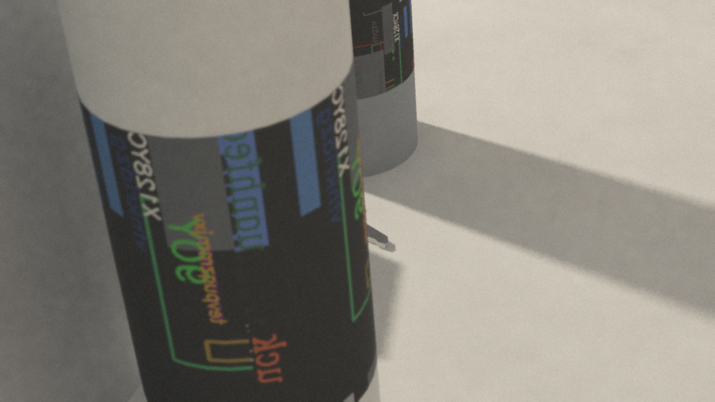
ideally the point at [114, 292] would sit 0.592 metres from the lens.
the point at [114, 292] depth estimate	0.444 metres
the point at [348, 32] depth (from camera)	0.343 metres
